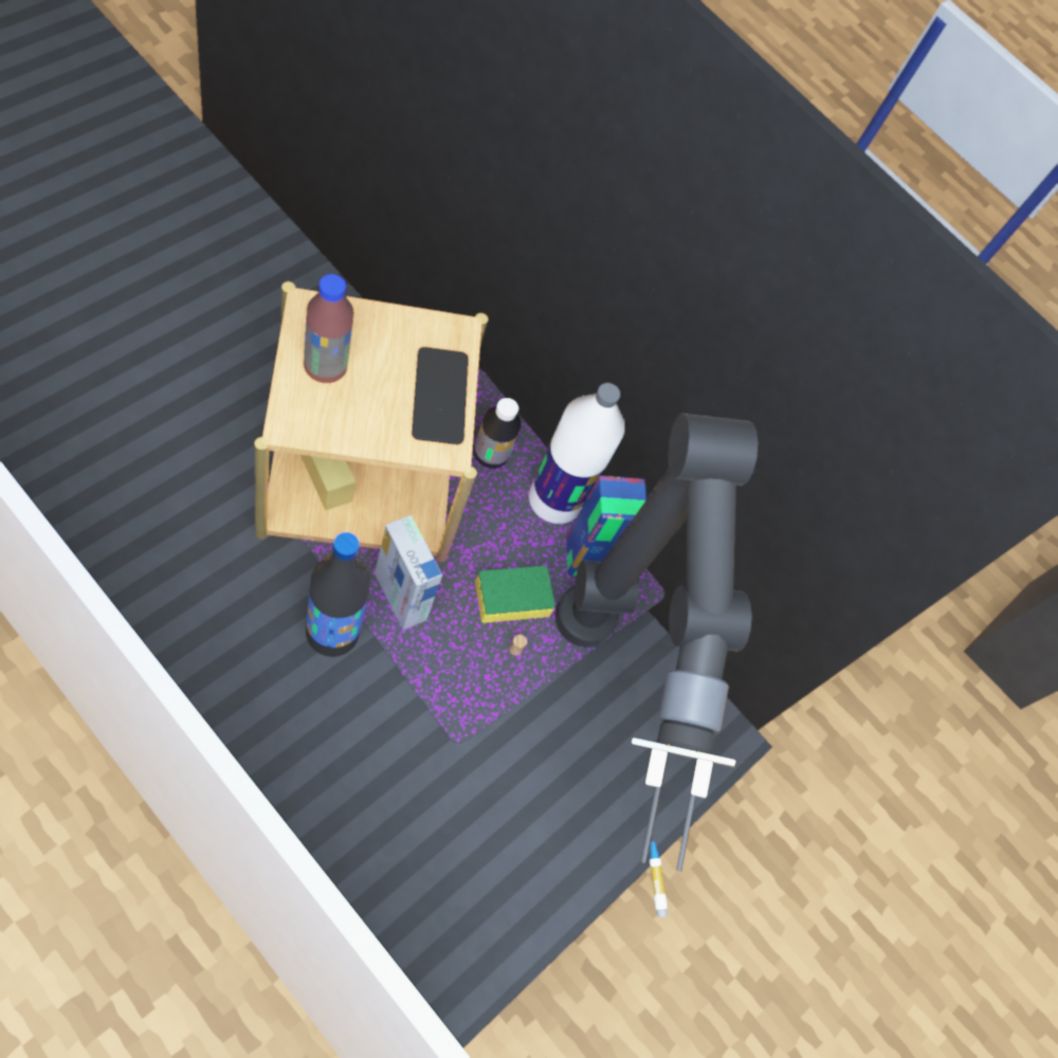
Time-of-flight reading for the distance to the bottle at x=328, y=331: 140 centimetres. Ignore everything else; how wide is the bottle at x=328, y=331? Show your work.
Distance from the camera ≈ 140.0 cm (your figure)
Edge pixels: (305, 327), (351, 330)
Span in the image = sqrt((351 - 305)^2 + (330 - 327)^2) = 46 px
Focal length ≈ 1150 px
True span = distance from the camera * span in the image / focal length = 140.0 * 46 / 1150 = 5.6 cm
